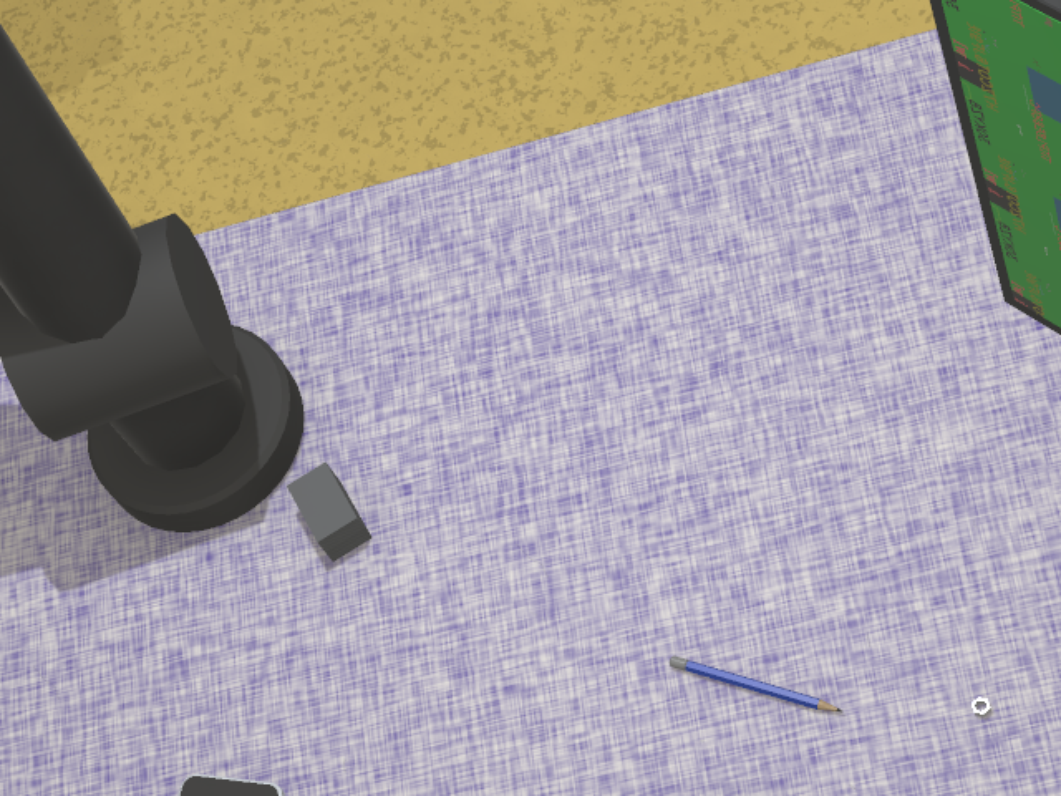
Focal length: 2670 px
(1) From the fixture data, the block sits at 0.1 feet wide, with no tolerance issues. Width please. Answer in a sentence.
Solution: The true width of the block is 0.1 feet.
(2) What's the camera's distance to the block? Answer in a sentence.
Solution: In camera coordinates, the block has a depth of 5.6 feet.
